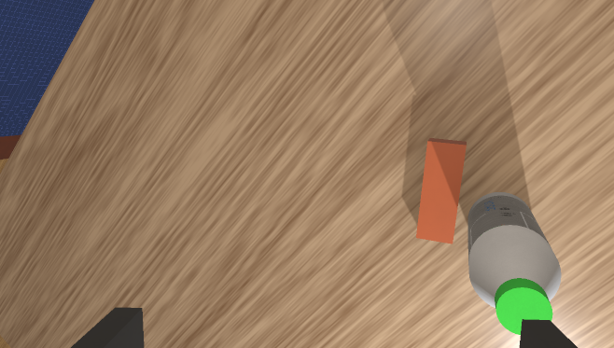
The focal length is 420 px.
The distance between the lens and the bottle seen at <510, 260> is 26.6 cm.
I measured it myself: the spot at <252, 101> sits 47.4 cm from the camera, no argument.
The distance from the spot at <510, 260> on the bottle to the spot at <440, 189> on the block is 13.1 cm.
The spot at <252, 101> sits 47.4 cm from the camera.
